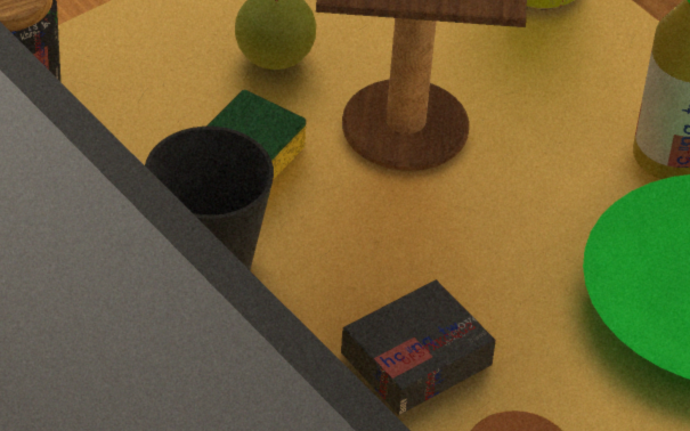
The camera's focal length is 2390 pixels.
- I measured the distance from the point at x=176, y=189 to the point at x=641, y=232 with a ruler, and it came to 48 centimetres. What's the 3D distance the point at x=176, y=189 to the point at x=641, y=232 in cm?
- 48 centimetres
